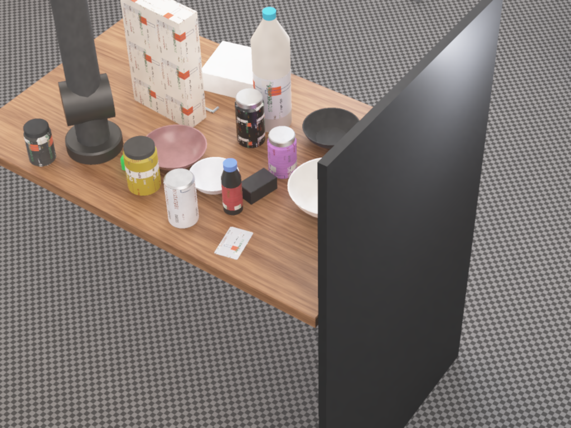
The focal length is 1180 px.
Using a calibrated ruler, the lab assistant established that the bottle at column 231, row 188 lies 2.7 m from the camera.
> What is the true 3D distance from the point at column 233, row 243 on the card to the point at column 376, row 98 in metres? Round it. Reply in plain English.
The segment joining the point at column 233, row 243 on the card and the point at column 376, row 98 has a length of 1.8 m.
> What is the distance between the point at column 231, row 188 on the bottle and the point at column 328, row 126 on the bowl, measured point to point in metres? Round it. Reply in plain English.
The point at column 231, row 188 on the bottle and the point at column 328, row 126 on the bowl are 0.4 m apart.
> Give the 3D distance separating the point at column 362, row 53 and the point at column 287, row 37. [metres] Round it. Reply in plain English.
The Euclidean distance from the point at column 362, row 53 to the point at column 287, row 37 measures 1.8 m.
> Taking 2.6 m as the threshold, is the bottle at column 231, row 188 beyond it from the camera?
Yes
